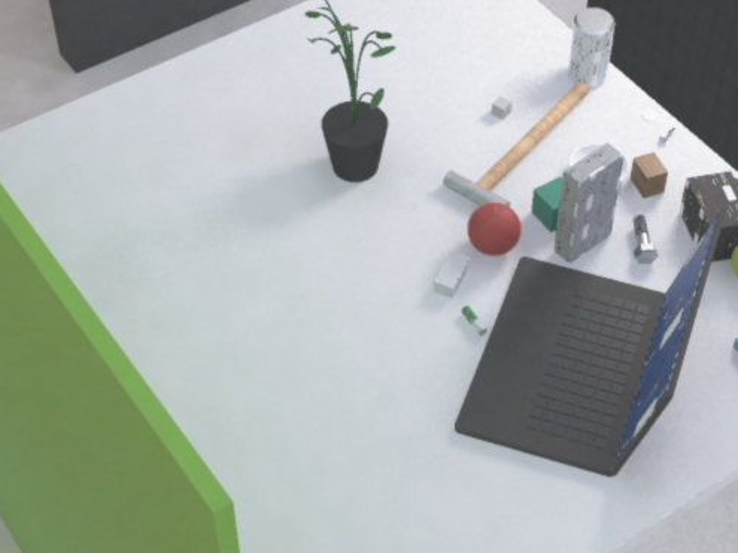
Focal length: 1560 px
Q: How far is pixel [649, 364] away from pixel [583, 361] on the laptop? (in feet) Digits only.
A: 0.3
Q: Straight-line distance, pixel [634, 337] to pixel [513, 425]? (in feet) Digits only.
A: 0.8
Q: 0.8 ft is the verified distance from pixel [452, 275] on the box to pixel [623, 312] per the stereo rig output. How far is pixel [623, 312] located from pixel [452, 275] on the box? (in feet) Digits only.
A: 0.8
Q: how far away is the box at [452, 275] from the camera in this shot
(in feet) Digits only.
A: 7.2
